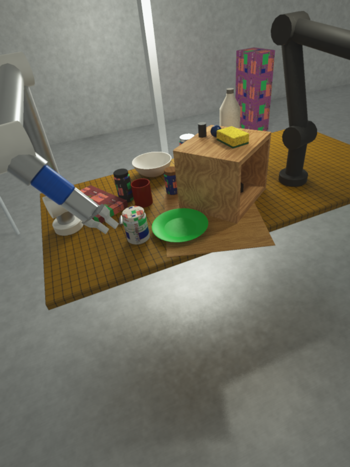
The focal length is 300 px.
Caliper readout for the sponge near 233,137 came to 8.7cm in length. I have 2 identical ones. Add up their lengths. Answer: 17.4cm.
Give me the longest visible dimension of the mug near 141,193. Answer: 8.8cm.
